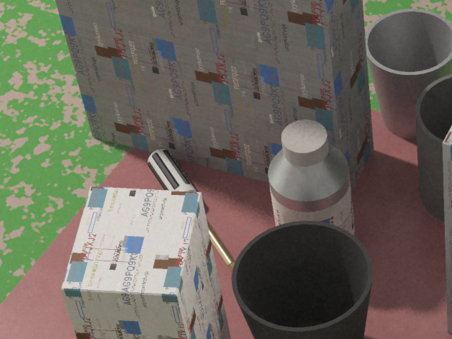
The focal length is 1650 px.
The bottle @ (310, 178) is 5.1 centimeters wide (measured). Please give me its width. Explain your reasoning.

Real size ≈ 5.1 cm (as stated)
There's nothing to calculate: the width is 5.1 cm.
